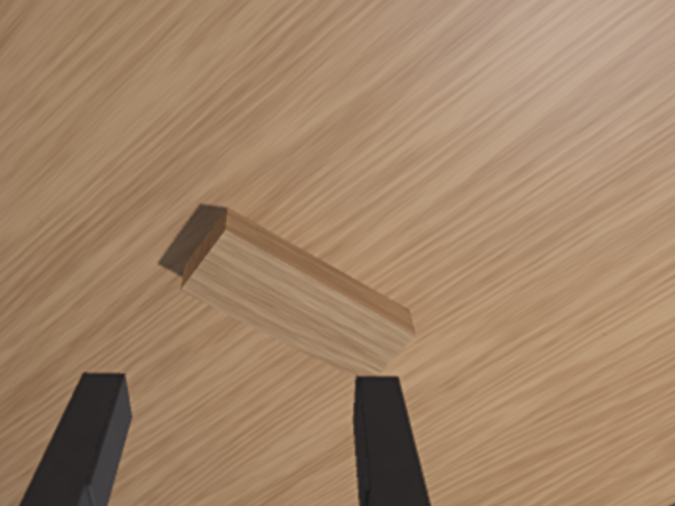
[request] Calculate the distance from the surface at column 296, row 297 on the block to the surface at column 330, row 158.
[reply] Approx. 0.062 meters
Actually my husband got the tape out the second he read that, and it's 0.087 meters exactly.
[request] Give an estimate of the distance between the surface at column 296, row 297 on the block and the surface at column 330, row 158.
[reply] 0.087 meters
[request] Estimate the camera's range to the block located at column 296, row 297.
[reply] Approx. 0.437 meters
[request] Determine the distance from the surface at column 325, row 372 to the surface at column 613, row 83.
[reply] Approx. 0.261 meters
